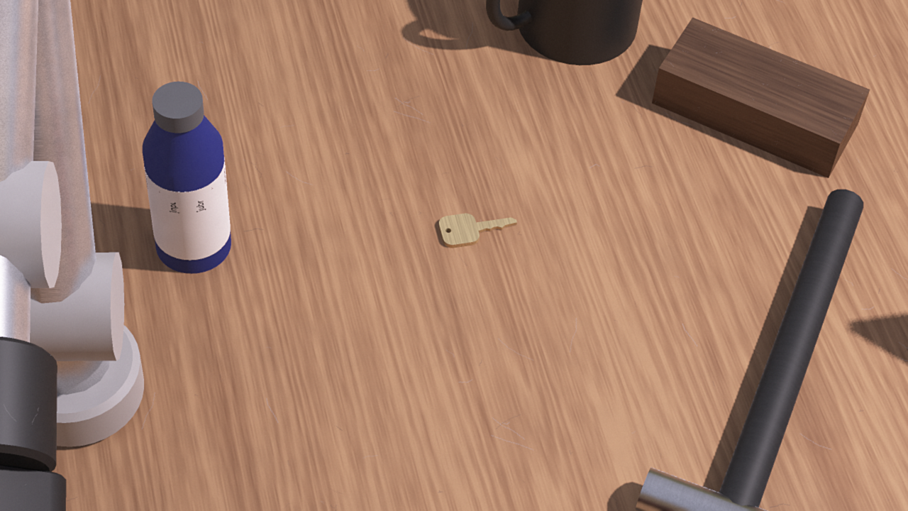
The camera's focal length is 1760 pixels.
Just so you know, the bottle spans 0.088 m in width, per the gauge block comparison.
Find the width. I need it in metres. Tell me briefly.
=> 0.088 m
